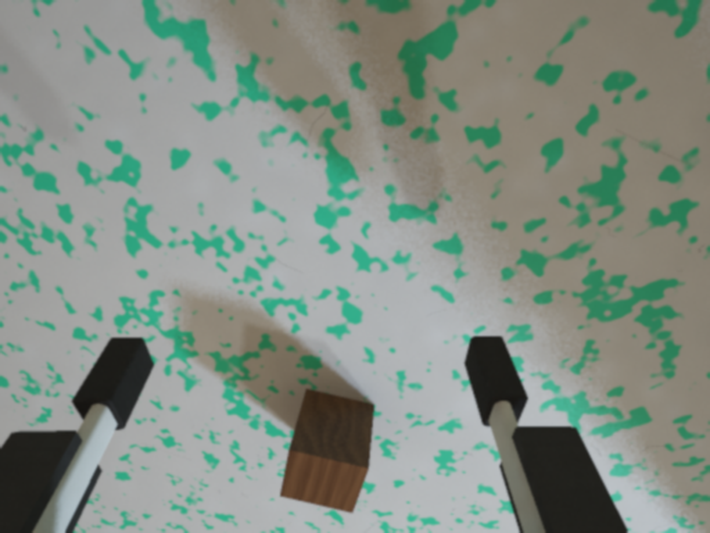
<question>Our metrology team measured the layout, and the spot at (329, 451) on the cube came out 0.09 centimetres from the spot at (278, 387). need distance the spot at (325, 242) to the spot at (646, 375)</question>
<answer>13.5 centimetres.</answer>
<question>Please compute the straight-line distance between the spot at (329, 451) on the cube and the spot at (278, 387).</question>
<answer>It looks closer to 4 centimetres, so I'd double-check that 0.09 centimetres.</answer>
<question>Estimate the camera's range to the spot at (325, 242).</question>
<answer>14.8 centimetres.</answer>
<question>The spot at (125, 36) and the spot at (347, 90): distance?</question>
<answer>6.7 centimetres.</answer>
